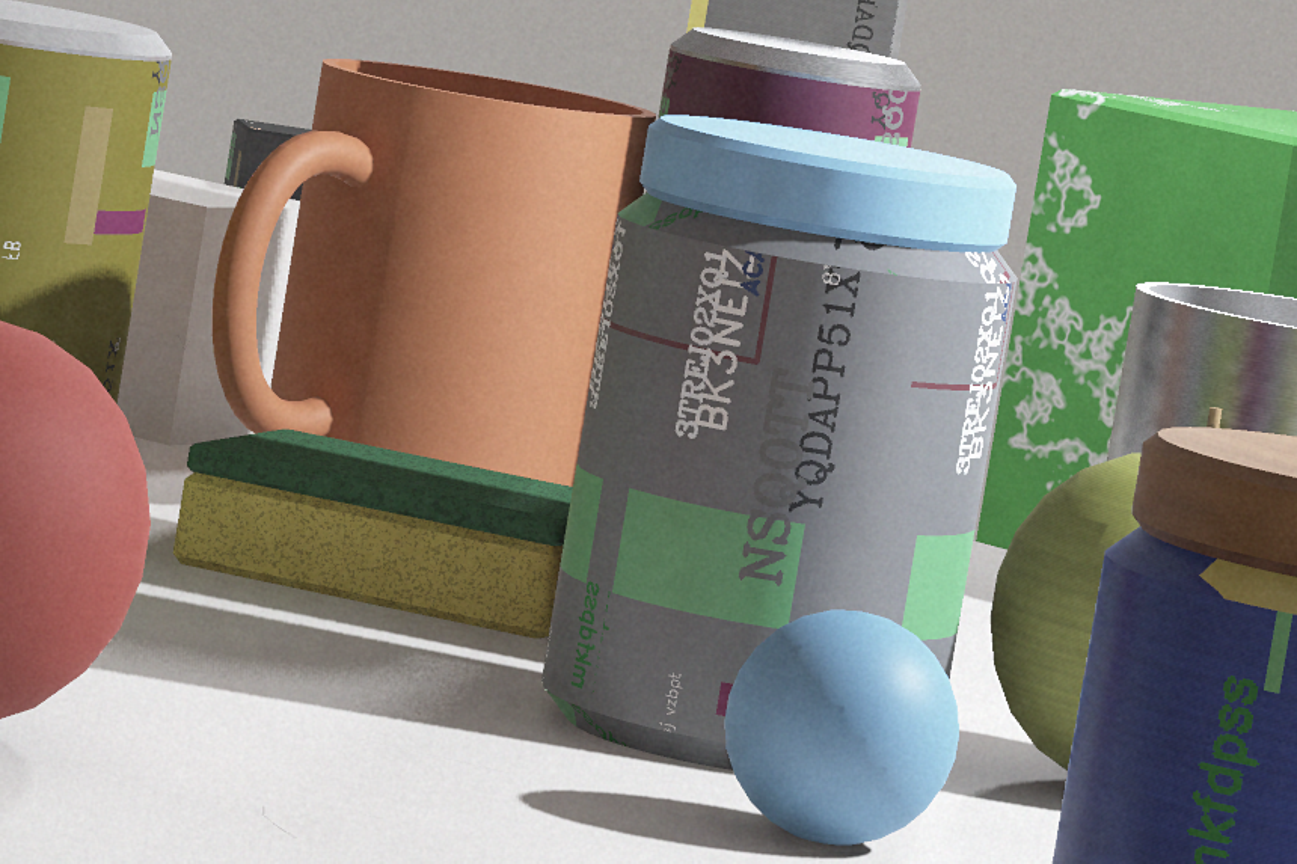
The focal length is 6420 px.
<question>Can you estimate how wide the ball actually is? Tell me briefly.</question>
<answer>42 millimeters or so.</answer>
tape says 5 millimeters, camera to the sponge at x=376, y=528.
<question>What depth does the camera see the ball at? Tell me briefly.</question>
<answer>Roughly 1153 millimeters.</answer>
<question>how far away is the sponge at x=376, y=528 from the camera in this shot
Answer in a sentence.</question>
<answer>That 5 millimeters doesn't fit this picture. I'd estimate 1369 millimeters.</answer>
